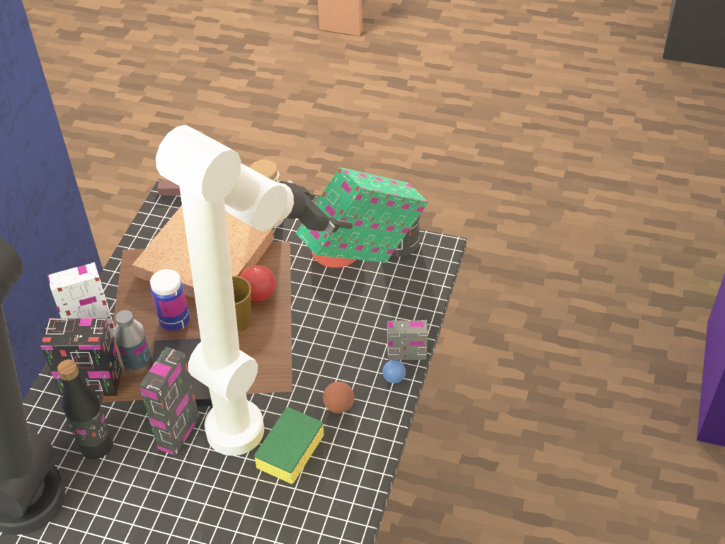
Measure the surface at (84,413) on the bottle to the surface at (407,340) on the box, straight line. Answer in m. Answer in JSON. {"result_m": 0.59}
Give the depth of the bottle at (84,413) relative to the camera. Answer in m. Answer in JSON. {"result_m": 1.76}
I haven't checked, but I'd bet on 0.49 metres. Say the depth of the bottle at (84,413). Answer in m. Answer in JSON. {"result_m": 1.76}
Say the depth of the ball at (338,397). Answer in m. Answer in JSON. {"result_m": 1.88}
